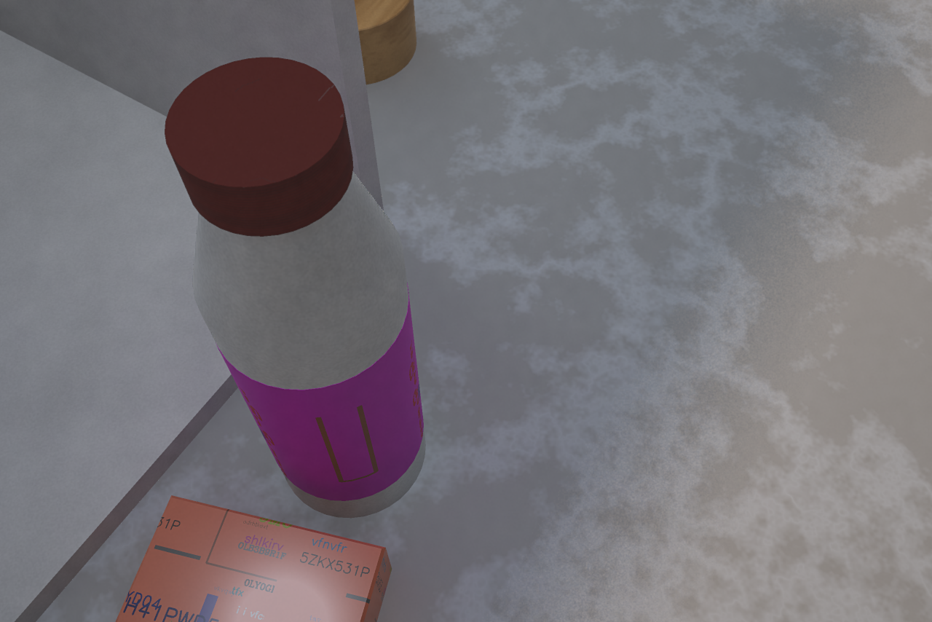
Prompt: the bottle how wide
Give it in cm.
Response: approx. 4.2 centimeters

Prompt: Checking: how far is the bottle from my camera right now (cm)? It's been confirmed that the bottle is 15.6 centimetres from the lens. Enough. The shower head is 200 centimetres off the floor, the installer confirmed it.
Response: 15.6 centimeters

